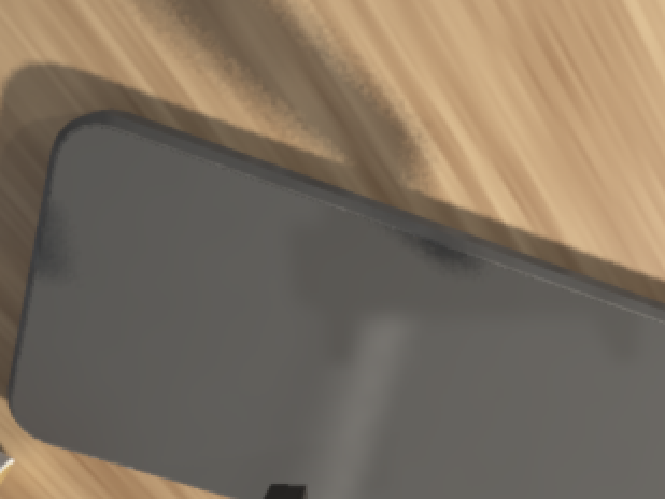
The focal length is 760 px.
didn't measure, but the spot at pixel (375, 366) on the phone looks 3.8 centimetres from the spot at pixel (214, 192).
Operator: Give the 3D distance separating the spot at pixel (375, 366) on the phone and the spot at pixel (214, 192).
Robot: 4.3 centimetres
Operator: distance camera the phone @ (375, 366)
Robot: 14.3 centimetres
